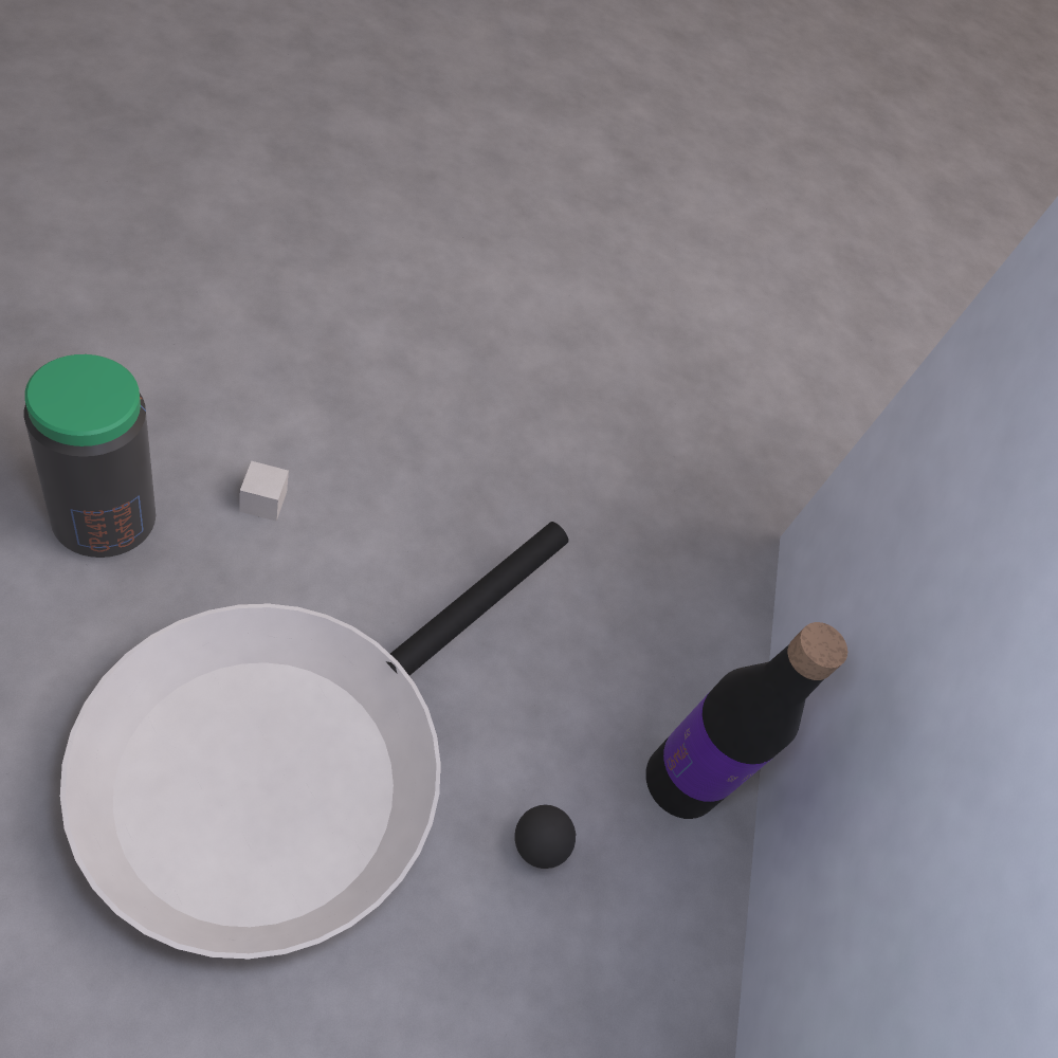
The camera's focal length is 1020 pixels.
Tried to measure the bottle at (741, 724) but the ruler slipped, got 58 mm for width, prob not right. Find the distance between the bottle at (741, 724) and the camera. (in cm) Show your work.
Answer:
Real span ≈ 5.8 cm
Opposite edges: (716, 686), (781, 751)
Span in pixels = √((781 − 716)² + (751 − 686)²) = 92 px
Depth = focal length × real span / span in pixels = 1020 × 5.8 / 92 = 64.3 cm
